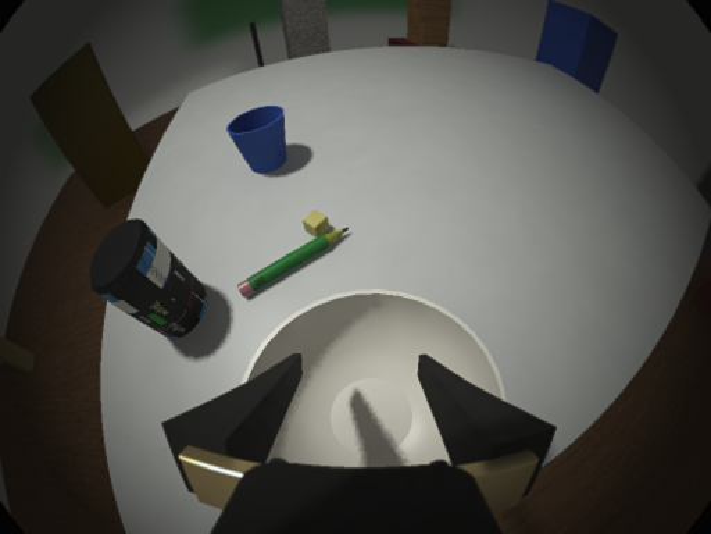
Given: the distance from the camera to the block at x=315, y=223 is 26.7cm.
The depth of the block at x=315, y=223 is 26.7cm.
